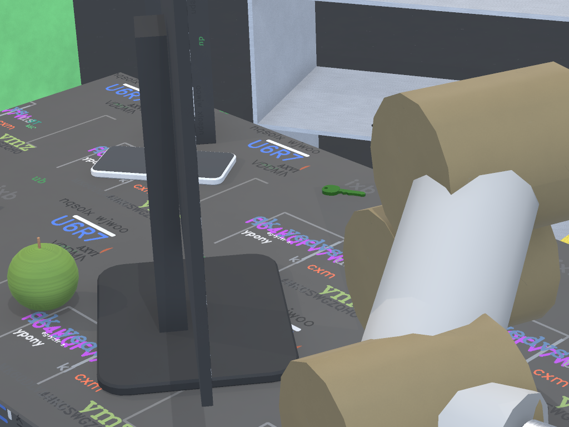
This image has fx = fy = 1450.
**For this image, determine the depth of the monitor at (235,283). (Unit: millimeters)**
1345

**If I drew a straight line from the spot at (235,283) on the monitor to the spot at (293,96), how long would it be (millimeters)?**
1475

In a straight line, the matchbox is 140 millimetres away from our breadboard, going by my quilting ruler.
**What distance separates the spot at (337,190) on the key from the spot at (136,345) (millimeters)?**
366

